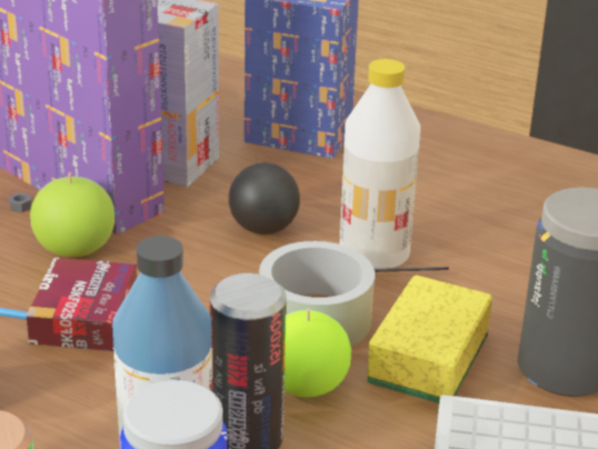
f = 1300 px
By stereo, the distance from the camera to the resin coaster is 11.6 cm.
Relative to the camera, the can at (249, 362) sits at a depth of 88.8 cm.
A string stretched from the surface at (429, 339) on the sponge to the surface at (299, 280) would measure 15.5 cm.
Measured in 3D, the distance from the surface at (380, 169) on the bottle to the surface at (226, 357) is 28.6 cm.
